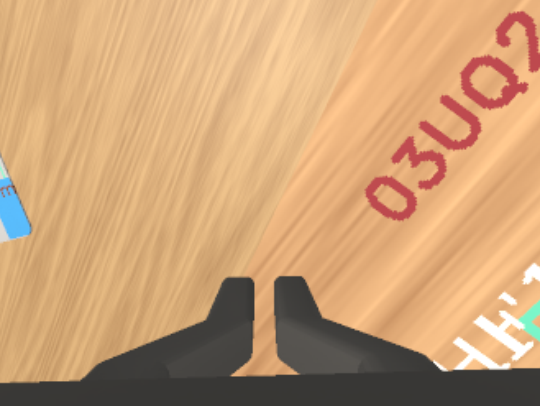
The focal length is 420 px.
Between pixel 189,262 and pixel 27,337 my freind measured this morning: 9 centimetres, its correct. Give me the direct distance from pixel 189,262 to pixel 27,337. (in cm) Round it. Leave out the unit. 9
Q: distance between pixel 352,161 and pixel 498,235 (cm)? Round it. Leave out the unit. 6
